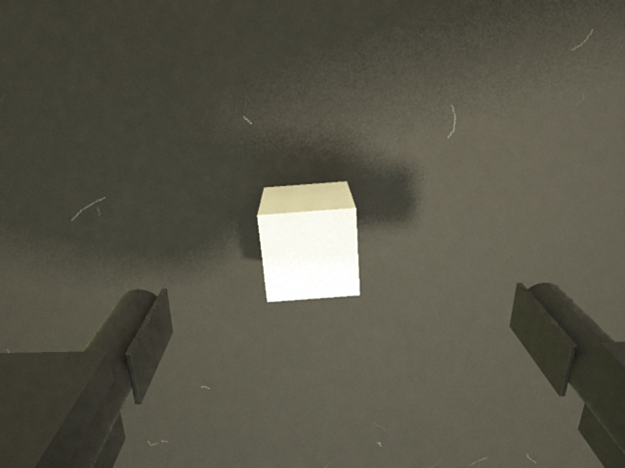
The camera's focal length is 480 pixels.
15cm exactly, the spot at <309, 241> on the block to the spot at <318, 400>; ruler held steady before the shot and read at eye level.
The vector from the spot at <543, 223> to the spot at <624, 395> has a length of 18cm.
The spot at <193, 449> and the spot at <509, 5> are 35.1cm apart.
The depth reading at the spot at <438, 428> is 35.1cm.
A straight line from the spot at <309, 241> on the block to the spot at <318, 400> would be 15cm long.
